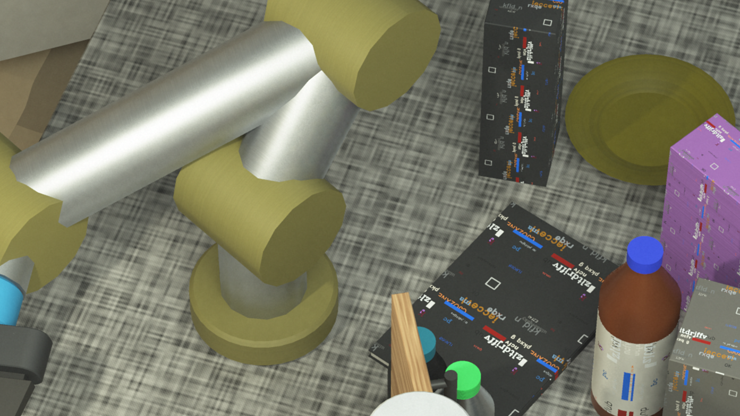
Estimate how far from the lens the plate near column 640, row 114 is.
around 3.11 metres

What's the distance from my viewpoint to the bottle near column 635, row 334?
around 2.78 metres

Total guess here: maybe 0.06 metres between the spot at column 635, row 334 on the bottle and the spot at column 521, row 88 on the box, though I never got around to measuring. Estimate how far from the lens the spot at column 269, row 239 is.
around 2.79 metres

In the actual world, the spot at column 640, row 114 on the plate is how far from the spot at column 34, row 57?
around 1.36 metres

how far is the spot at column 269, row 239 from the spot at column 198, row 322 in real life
around 0.18 metres

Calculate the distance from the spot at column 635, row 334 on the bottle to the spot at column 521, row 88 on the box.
around 0.29 metres

